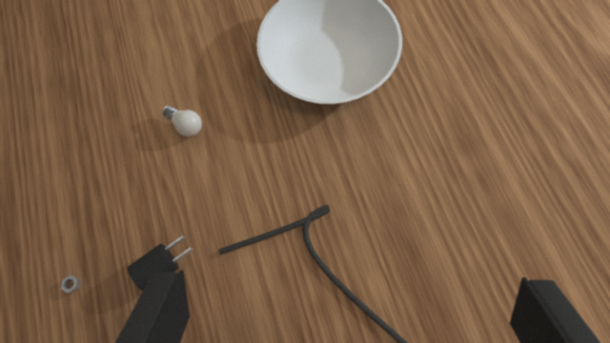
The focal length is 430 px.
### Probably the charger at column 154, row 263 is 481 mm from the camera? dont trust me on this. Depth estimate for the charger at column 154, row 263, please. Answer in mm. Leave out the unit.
352

